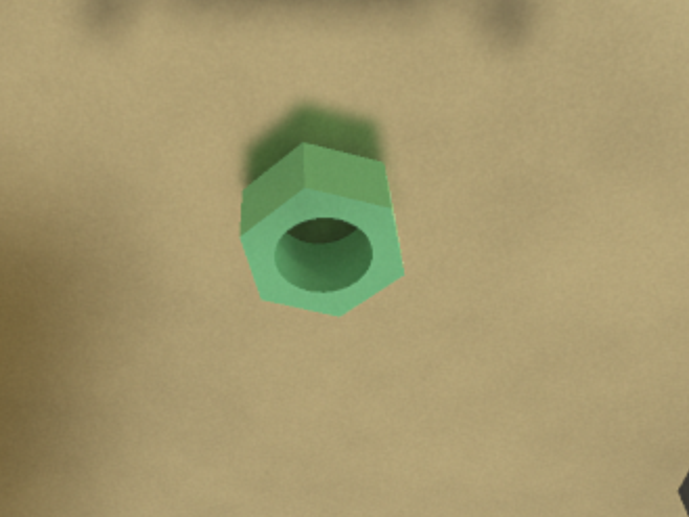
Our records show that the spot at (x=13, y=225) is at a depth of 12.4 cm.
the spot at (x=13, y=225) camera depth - 12.4 cm
